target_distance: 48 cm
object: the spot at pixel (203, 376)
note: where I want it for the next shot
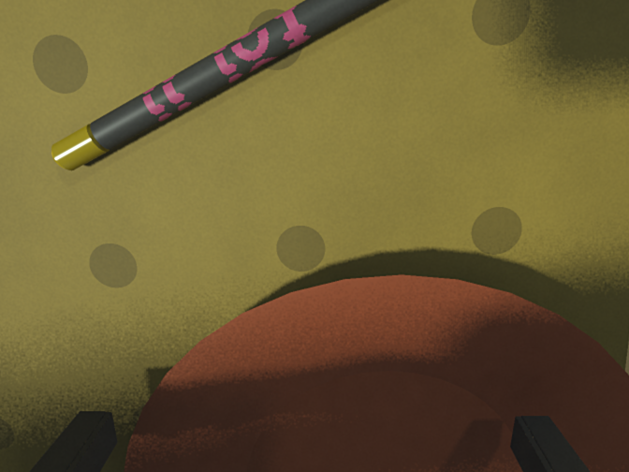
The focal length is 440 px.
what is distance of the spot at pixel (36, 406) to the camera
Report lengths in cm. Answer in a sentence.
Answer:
It's 13.3 cm away.
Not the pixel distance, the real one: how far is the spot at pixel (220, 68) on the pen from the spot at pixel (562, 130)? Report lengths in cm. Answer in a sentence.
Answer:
It's about 8 cm.
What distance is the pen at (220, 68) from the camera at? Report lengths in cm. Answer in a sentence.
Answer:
That's 9.5 cm.
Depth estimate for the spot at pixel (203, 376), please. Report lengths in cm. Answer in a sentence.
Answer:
It's 11.2 cm away.
